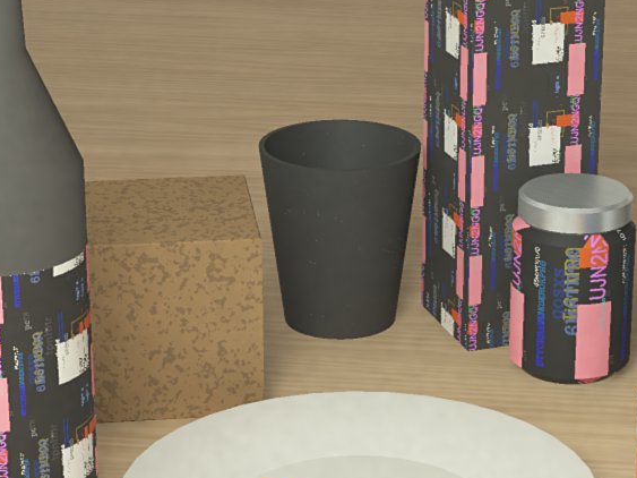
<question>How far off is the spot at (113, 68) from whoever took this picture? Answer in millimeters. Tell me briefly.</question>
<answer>I'd estimate 1778 mm.</answer>
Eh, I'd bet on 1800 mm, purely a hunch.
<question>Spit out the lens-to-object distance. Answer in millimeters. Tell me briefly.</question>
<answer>That's 1778 mm.</answer>
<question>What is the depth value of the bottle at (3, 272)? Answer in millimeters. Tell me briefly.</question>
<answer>I'd estimate 967 mm.</answer>
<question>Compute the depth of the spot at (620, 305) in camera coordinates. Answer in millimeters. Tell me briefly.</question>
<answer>Maybe 1213 mm.</answer>
